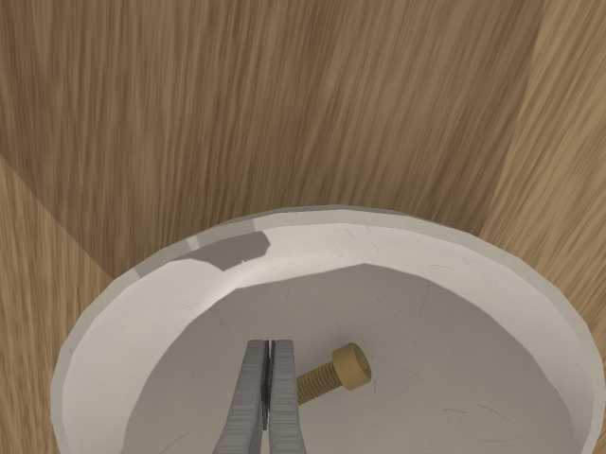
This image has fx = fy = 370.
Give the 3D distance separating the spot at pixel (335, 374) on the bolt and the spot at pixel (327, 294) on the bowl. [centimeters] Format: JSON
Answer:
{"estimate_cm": 3}
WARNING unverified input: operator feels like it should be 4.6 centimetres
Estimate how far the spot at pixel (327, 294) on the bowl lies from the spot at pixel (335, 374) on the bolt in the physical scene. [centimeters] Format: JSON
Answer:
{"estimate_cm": 3}
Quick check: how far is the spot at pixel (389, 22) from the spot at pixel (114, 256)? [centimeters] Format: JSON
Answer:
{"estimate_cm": 12}
